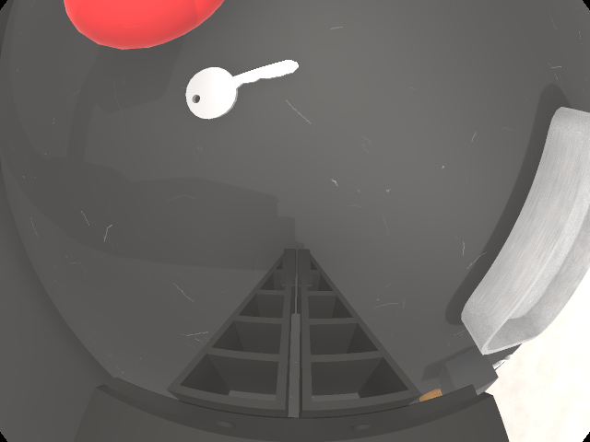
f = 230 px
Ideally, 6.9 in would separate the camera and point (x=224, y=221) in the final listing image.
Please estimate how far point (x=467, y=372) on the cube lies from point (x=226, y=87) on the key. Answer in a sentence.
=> Between point (x=467, y=372) on the cube and point (x=226, y=87) on the key, the distance is 14 in.
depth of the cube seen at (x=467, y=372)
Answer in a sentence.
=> Measured from the camera, the cube seen at (x=467, y=372) is 6.9 in away.
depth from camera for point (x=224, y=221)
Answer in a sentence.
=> The range from the camera to point (x=224, y=221) is 4.5 in.
